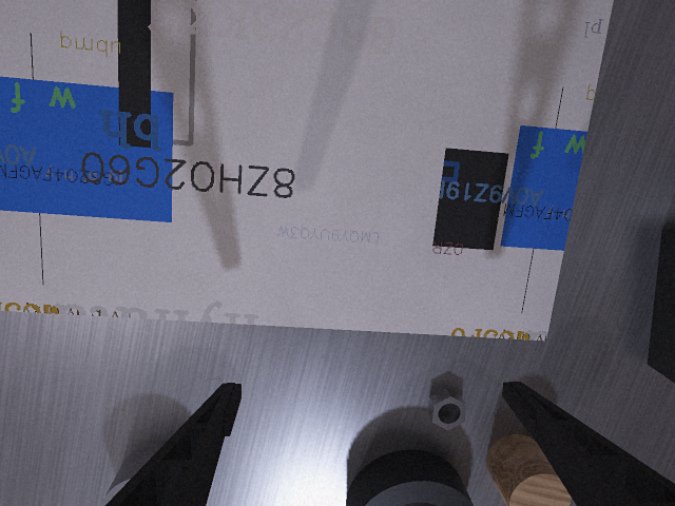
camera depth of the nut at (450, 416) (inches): 8
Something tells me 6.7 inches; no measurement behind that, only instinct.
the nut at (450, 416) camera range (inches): 8
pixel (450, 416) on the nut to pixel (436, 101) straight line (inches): 4.7
